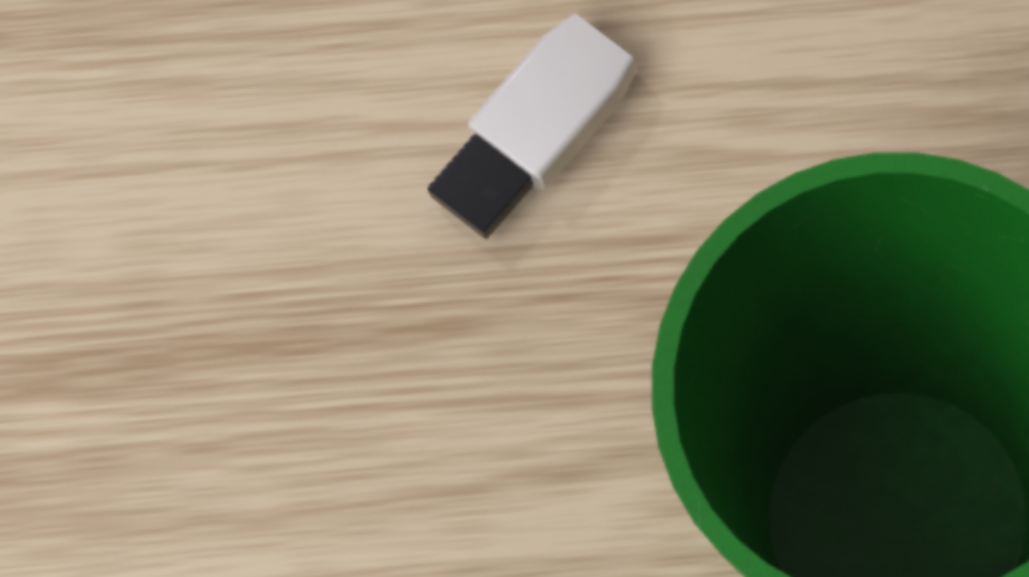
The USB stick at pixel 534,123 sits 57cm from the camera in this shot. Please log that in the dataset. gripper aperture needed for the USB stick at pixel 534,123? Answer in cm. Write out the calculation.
Distance from the camera ~ 57.0 cm (from the question)
Edge pixels: (494, 94), (570, 160)
Span in the image = sqrt((570 - 494)**2 + (160 - 94)**2) = 101 px
Focal length ~ 3560 px
Physical span = distance from the camera * span in the image / focal length = 57.0 * 101 / 3560 = 1.6 cm
